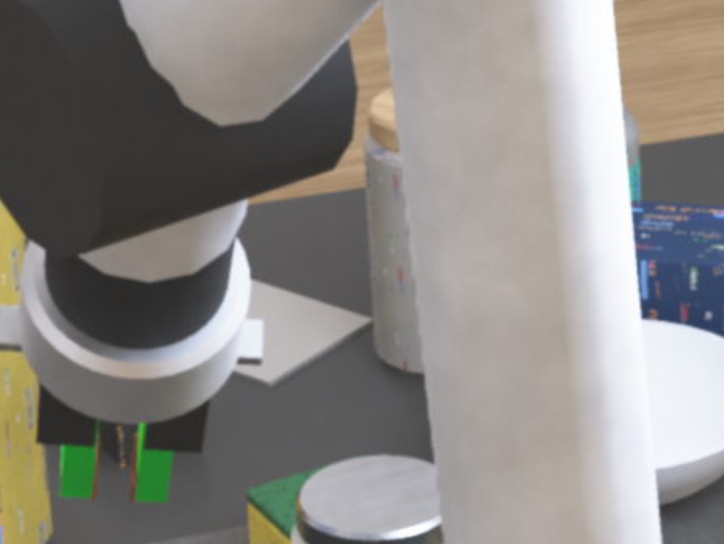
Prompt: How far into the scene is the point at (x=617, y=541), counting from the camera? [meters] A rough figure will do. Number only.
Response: 1.3

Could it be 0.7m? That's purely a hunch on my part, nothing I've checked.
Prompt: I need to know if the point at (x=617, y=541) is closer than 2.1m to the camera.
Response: Yes

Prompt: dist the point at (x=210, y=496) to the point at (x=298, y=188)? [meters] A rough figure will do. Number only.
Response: 2.4

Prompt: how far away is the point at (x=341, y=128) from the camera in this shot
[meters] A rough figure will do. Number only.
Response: 1.4

